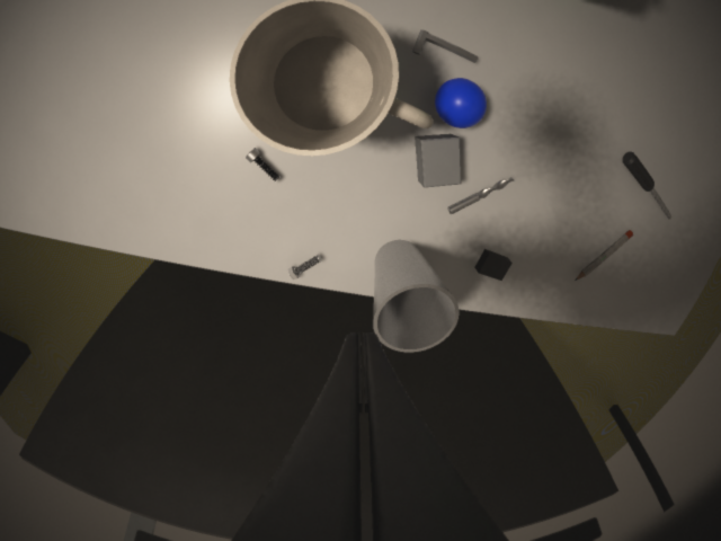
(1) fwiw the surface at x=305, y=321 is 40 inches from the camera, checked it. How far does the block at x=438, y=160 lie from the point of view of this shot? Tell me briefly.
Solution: In camera coordinates, the block at x=438, y=160 has a depth of 12.2 inches.
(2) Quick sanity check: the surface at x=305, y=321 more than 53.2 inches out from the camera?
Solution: nope
